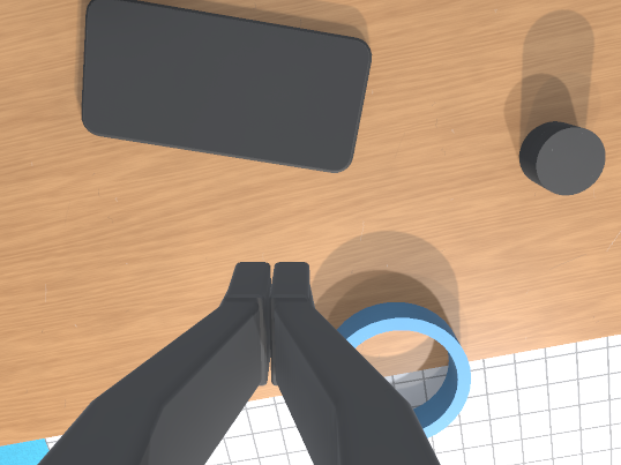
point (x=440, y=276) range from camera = 39 cm
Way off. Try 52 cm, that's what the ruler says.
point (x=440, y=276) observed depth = 52 cm
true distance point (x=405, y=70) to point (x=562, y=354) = 29 cm
